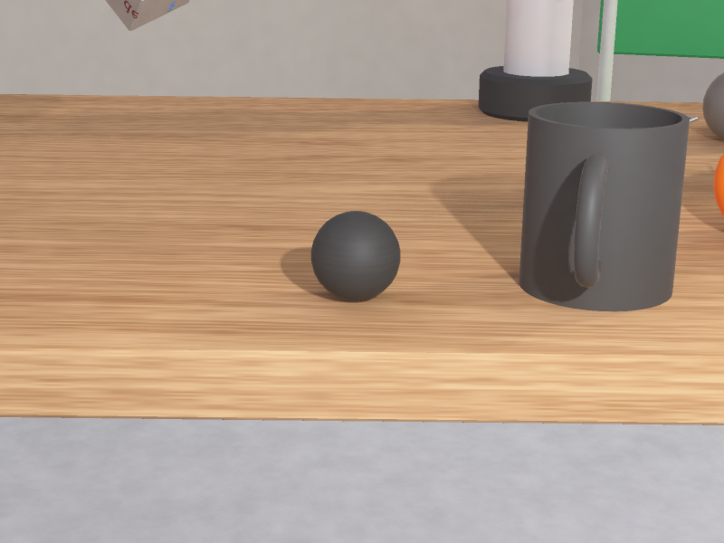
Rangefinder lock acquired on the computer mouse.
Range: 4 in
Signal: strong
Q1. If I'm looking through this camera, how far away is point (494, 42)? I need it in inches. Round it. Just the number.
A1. 186

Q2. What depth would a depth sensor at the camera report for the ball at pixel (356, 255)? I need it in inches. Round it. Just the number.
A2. 19

